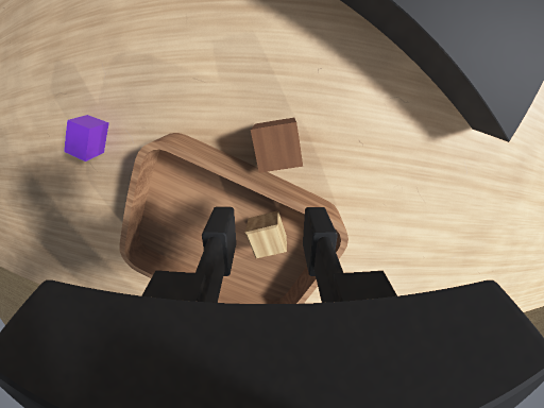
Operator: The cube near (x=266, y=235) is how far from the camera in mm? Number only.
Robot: 171
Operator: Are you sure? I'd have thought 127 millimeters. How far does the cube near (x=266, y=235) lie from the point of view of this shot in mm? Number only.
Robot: 171
